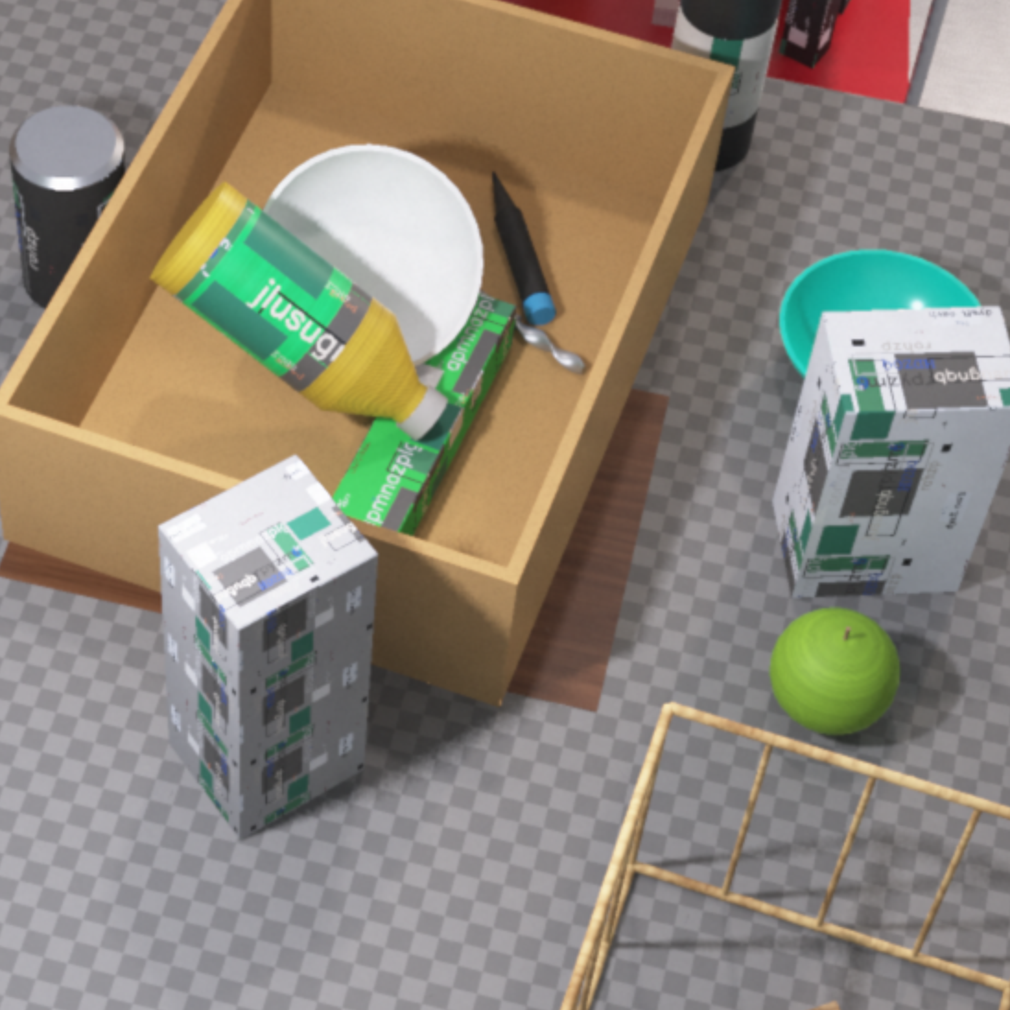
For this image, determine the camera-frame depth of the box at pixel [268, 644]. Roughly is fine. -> 130 centimeters
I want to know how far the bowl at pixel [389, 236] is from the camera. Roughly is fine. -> 160 centimeters
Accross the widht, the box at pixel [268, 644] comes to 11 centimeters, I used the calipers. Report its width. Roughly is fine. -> 11 centimeters
